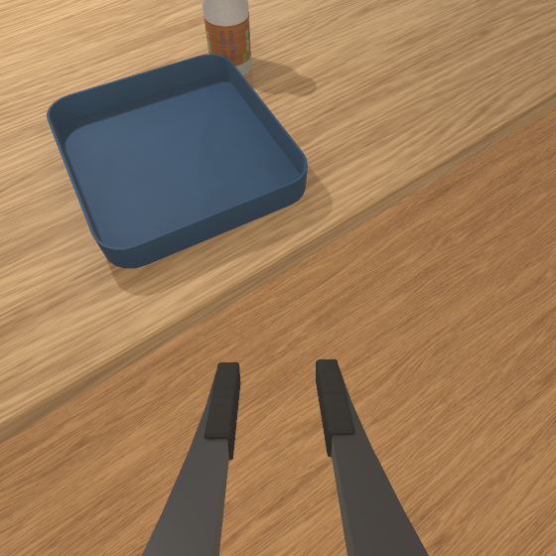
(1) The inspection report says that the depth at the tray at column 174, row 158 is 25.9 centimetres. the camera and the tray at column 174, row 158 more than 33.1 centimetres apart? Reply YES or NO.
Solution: NO
